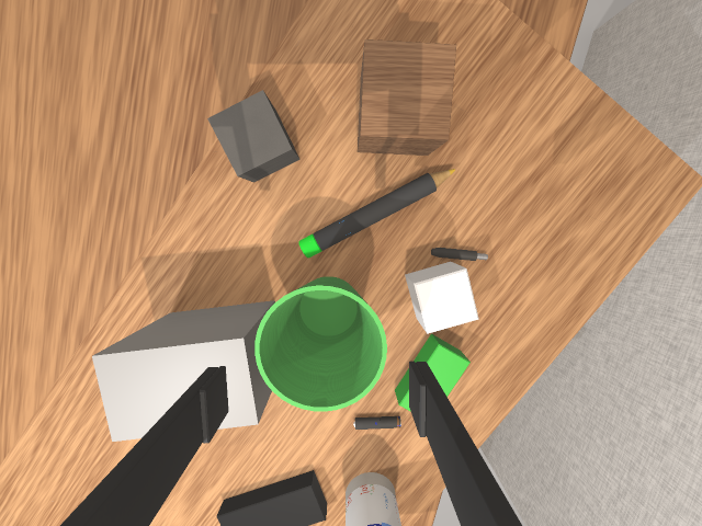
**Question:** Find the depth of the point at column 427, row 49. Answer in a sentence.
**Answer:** The point at column 427, row 49 sits 22.3 centimeters from the camera.

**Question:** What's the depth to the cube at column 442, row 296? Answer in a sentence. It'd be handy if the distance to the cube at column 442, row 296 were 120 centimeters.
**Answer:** Relative to the camera, the cube at column 442, row 296 sits at a depth of 26.6 centimeters.

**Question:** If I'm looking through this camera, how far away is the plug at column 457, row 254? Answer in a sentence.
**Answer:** Seen from the camera, the plug at column 457, row 254 lies at a depth of 29.6 centimeters.

